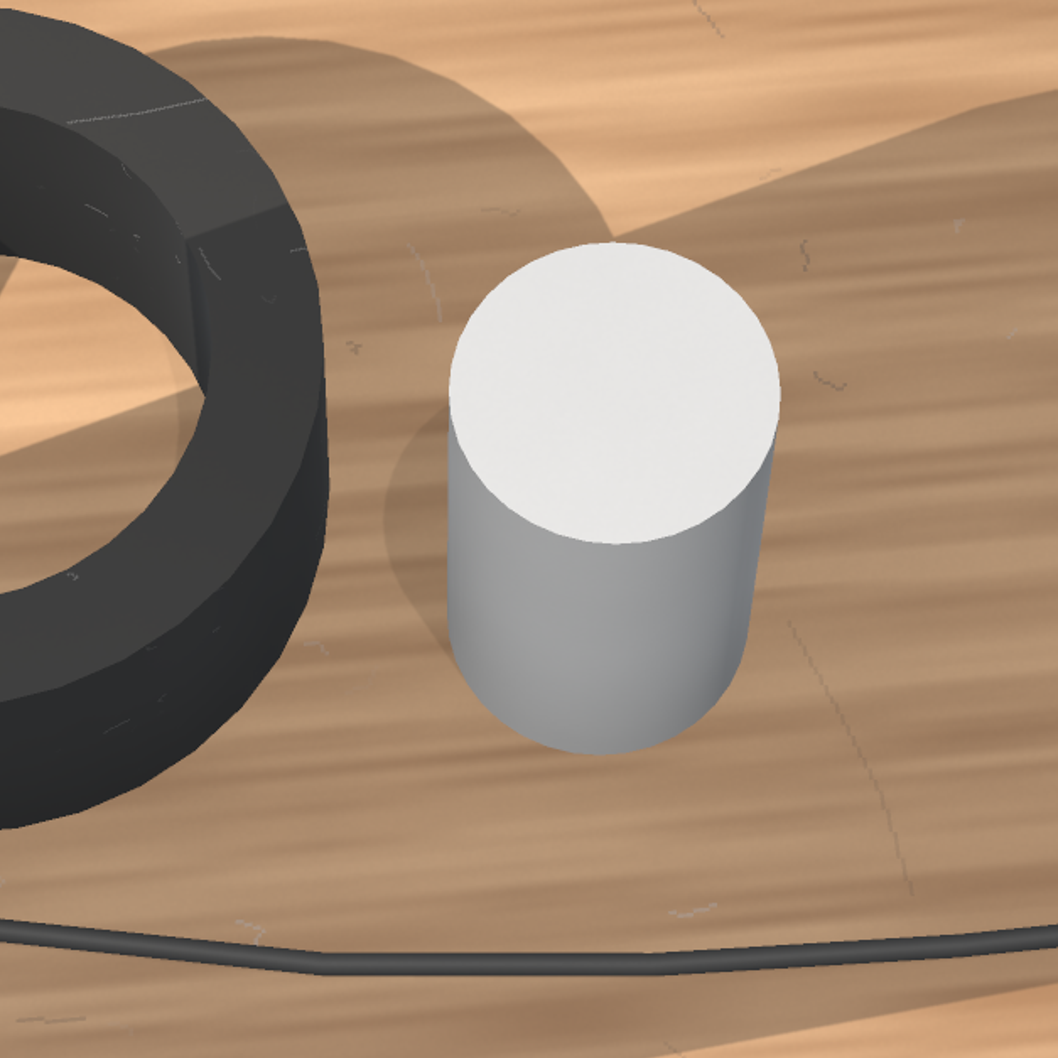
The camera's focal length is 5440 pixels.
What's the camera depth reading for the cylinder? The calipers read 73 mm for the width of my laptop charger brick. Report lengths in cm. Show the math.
Real span: about 4.2 cm
Edge pixels: (447, 496), (765, 501)
Span in pixels = sqrt((765 - 447)^2 + (501 - 496)^2) = 318 px
Depth = focal length * real span / span in pixels = 5440 * 4.2 / 318 = 71.8 cm
